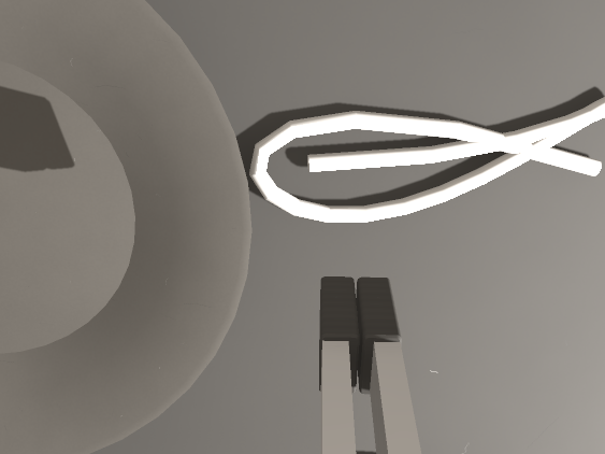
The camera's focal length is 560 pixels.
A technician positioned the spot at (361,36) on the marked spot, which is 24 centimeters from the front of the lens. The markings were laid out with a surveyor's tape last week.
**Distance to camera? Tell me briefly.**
The stated value is 24 centimeters.

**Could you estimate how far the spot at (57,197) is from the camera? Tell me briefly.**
The camera is 24 centimeters from the spot at (57,197).

